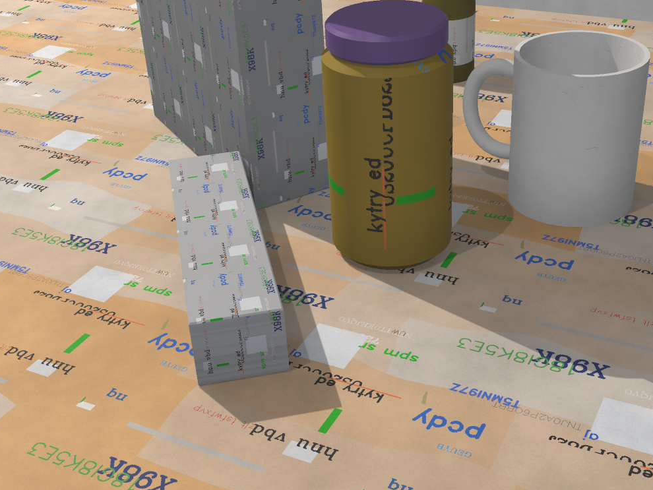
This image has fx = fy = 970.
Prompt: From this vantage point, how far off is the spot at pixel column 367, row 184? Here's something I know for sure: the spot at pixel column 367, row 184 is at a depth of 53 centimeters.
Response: 53 centimeters

